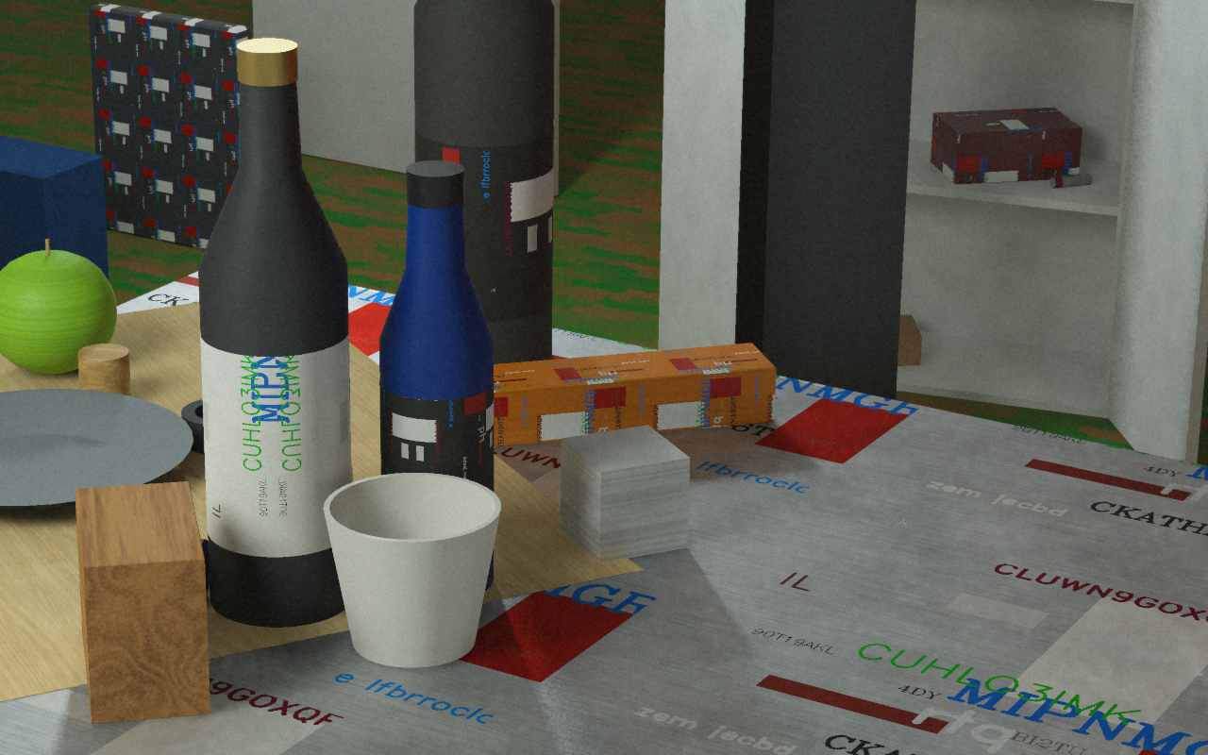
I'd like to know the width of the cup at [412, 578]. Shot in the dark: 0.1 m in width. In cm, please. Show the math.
Distance ≈ 149.6 cm
Edges: (337, 570), (488, 570)
Size in pixels = 488 − 337 = 151 px
Focal length ≈ 2970 px
Actual size = distance × size in pixels ÷ focal length = 149.6 × 151 ÷ 2970 = 7.6 cm
